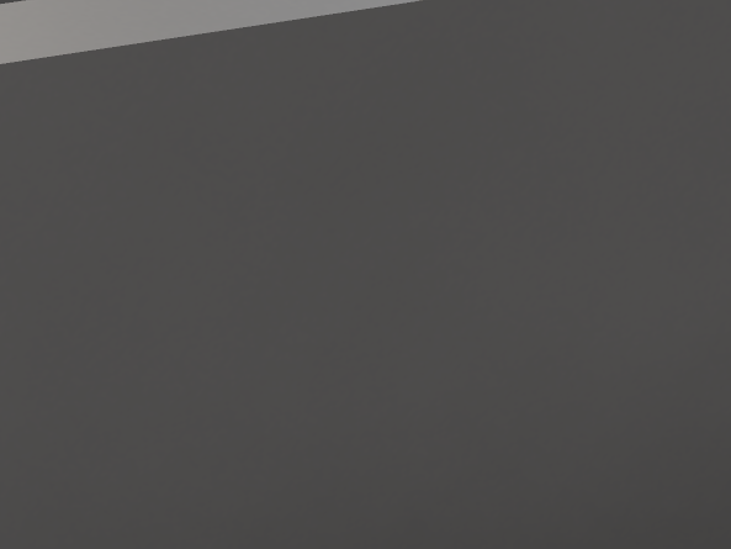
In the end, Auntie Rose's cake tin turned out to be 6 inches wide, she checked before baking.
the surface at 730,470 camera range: 18 inches
